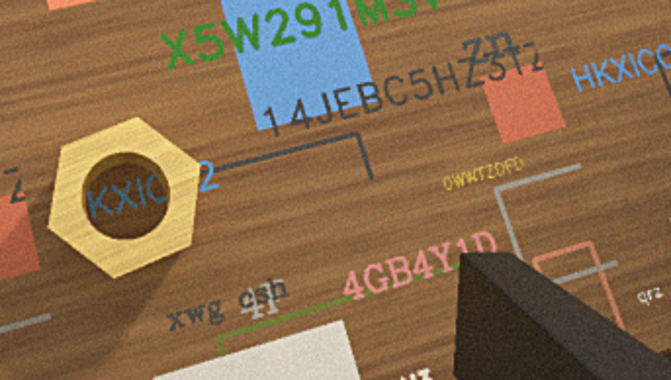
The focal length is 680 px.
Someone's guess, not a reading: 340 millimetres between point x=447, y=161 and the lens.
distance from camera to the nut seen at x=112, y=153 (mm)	181
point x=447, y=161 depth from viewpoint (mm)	232
